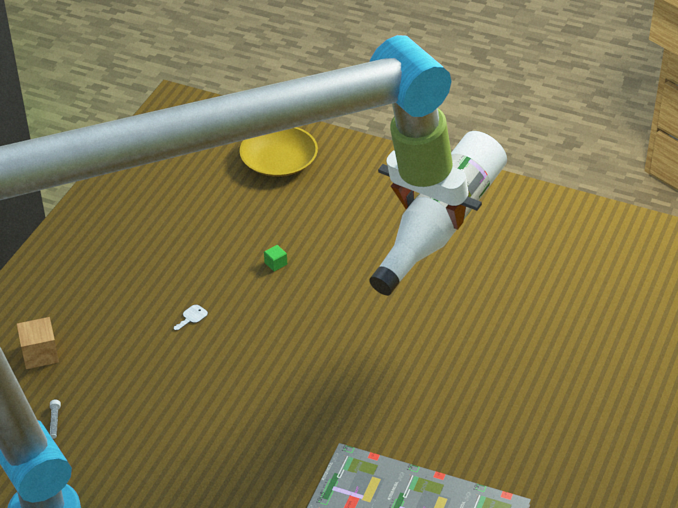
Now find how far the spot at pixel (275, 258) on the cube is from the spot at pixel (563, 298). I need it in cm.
About 37 cm
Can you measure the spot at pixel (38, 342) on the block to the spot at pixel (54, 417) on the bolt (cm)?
About 10 cm
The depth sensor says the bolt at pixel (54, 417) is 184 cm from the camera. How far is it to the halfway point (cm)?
92 cm
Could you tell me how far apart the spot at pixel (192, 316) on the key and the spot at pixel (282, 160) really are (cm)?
About 32 cm
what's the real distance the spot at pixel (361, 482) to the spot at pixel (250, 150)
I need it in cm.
About 61 cm
